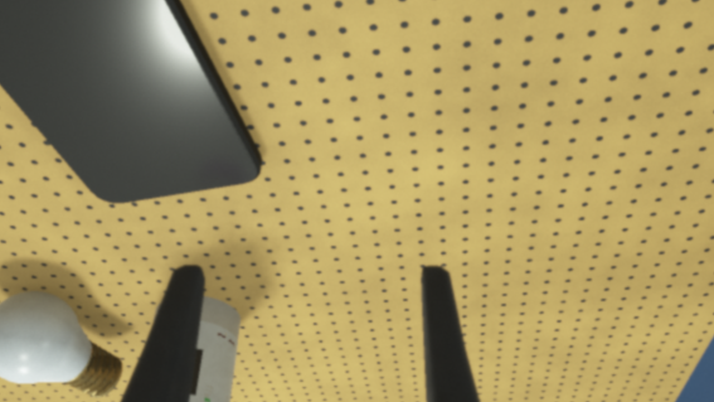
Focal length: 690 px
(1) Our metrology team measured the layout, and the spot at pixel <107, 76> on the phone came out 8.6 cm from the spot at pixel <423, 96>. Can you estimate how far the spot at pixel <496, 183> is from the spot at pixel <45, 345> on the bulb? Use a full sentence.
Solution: The 3D distance between the spot at pixel <45, 345> on the bulb and the spot at pixel <496, 183> comes to 17.6 cm.
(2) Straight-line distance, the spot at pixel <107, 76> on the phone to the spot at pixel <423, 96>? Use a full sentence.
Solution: The direct distance between the spot at pixel <107, 76> on the phone and the spot at pixel <423, 96> works out to 8.6 cm.
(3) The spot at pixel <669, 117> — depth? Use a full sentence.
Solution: The camera is separated from the spot at pixel <669, 117> by 20.1 cm.
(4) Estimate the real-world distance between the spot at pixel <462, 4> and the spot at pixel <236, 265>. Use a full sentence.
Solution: As the crow flies, the spot at pixel <462, 4> to the spot at pixel <236, 265> is 13.8 cm.
